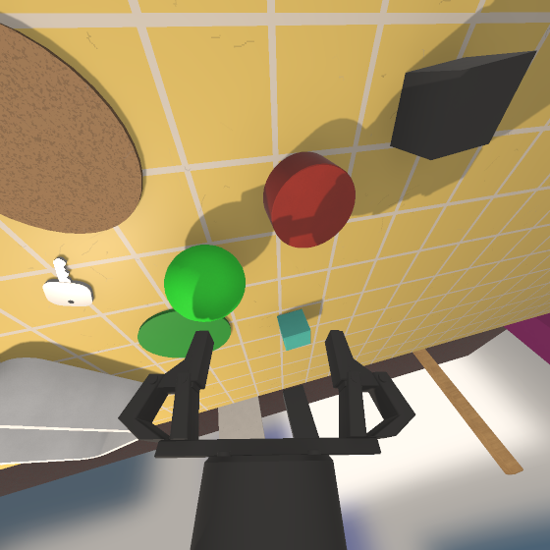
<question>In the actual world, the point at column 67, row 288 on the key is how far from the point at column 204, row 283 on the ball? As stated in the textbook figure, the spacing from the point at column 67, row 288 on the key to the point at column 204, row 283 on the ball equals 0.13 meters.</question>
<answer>0.13 meters.</answer>
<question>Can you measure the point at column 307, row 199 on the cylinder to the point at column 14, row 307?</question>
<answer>0.259 meters.</answer>
